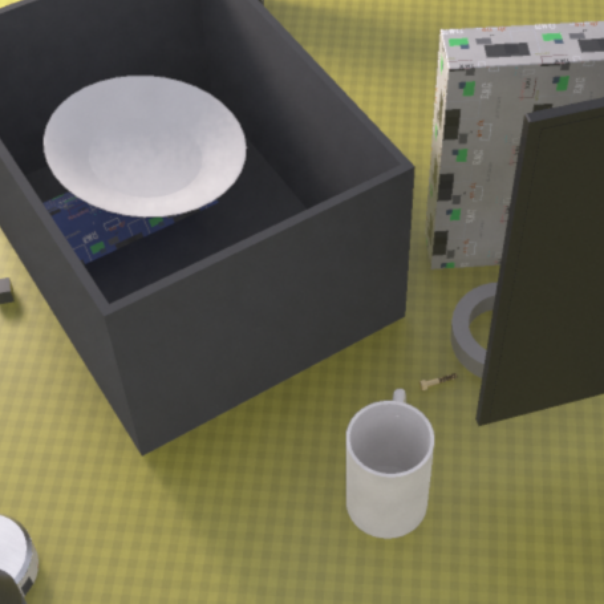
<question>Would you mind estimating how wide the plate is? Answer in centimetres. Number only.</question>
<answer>19.4</answer>
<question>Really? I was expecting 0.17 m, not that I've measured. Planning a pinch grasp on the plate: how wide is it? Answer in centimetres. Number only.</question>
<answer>19.4</answer>
